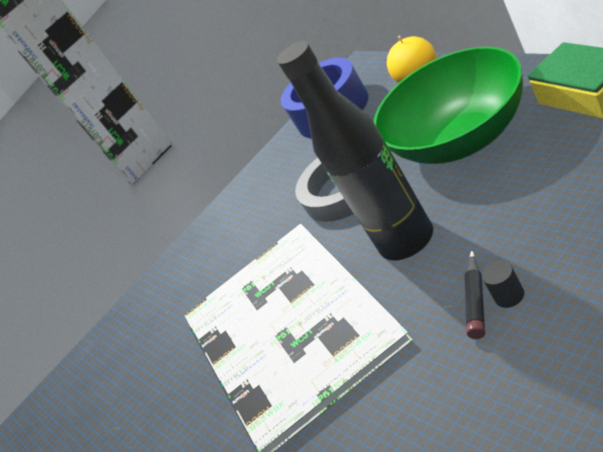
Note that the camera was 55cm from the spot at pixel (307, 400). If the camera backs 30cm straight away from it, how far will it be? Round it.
85cm.
